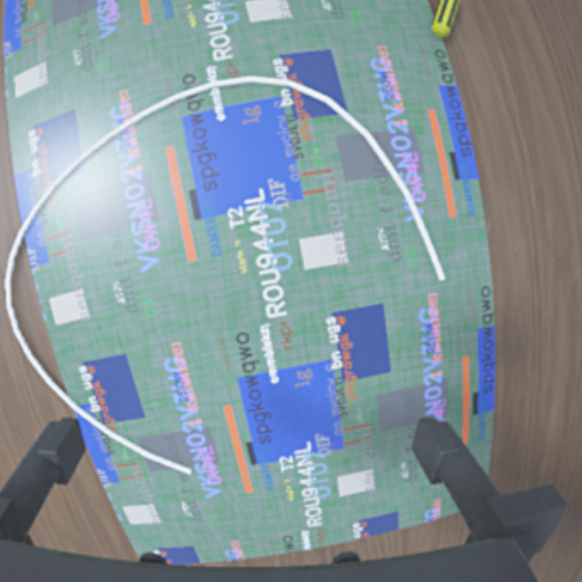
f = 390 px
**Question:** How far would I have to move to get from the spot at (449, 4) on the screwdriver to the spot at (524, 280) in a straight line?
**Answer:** Roughly 19.8 centimetres.

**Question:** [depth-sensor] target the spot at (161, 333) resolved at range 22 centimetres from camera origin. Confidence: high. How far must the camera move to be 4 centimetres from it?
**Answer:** 18 centimetres.

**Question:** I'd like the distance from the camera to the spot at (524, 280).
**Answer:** Roughly 23.7 centimetres.

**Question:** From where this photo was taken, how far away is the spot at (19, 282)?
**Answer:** Roughly 21 centimetres.

